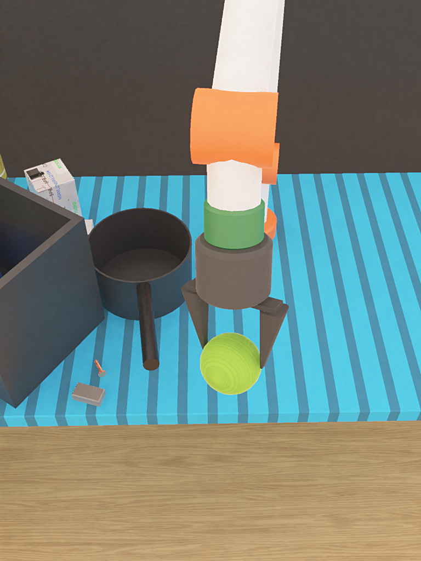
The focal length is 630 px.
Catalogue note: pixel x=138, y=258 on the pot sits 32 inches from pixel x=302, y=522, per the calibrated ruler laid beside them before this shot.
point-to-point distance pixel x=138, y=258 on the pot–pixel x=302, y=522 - 32 inches
